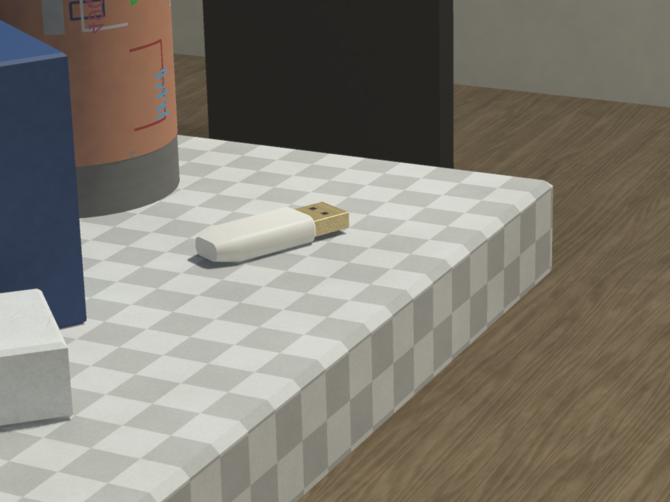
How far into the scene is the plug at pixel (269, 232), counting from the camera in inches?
19.4 in
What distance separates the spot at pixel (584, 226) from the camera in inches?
117.1 in
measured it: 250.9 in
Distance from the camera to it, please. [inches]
250.9 in
